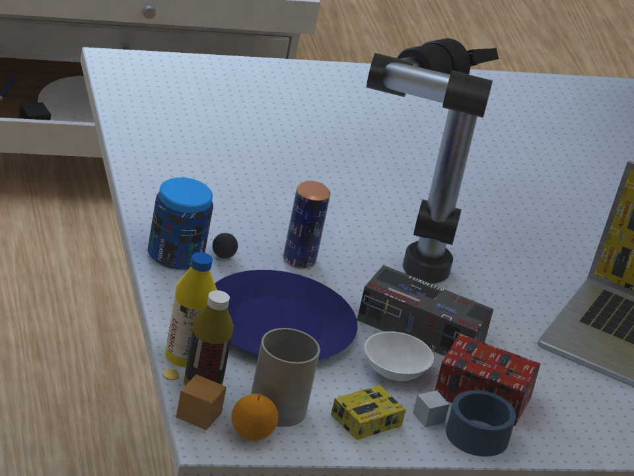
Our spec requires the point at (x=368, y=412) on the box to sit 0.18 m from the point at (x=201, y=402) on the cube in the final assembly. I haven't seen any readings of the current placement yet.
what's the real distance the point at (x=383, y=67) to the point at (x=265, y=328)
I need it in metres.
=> 0.5 m
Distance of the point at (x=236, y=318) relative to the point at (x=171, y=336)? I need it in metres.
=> 0.16 m
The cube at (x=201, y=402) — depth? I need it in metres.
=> 3.37 m
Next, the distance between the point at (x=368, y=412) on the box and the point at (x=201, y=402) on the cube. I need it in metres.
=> 0.24 m
